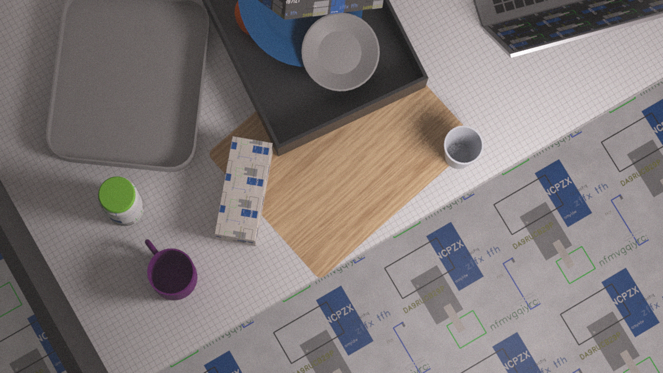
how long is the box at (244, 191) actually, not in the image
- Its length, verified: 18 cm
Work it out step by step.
Physical size = 18.0 cm (from the question)
So the length is 18.0 cm.
